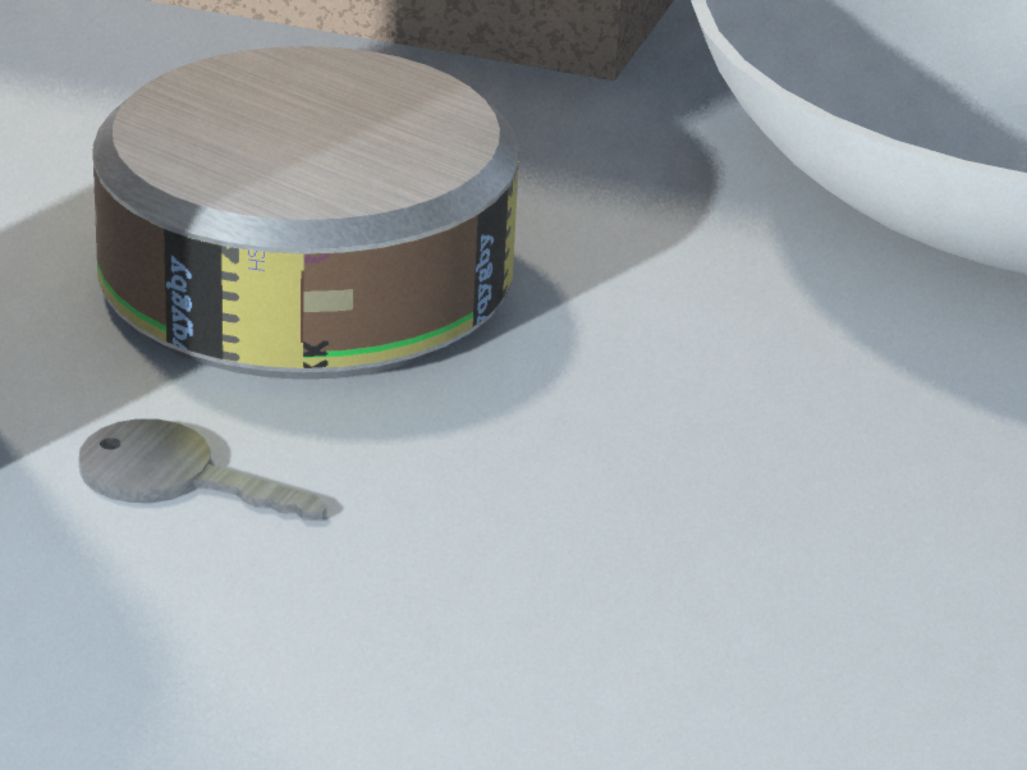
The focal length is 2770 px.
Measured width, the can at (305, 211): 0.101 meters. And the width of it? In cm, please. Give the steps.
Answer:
Physical size = 10.1 cm (your figure)
There's nothing to calculate: the width is 10.1 cm.
